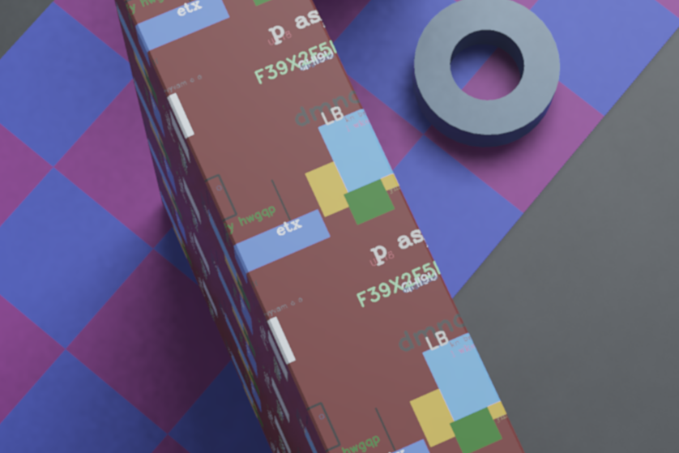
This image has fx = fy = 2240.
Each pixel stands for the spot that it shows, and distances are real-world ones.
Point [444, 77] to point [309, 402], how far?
33.4 cm

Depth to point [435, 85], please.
95.7 cm

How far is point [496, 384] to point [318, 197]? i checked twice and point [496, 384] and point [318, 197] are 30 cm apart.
30 cm

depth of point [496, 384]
94.6 cm

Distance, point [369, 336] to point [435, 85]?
31.9 cm

